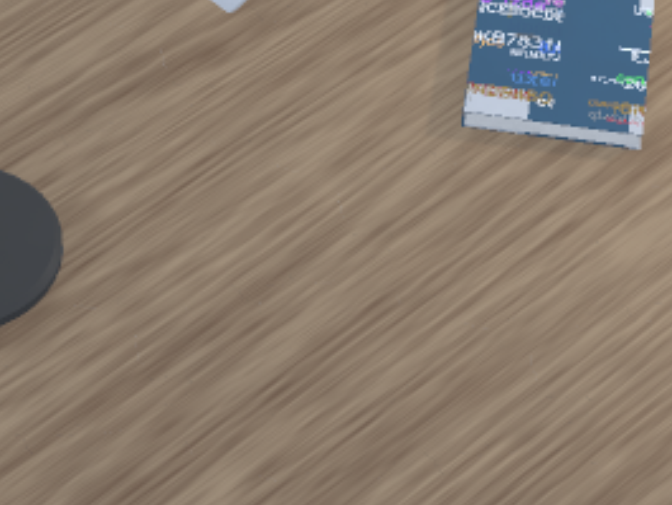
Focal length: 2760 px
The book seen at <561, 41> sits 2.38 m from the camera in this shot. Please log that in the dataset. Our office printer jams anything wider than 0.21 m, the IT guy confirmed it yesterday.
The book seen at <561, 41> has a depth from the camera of 2.38 m.
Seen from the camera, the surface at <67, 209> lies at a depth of 2.26 m.
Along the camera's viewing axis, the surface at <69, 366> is 2.16 m out.
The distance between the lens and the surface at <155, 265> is 2.23 m.
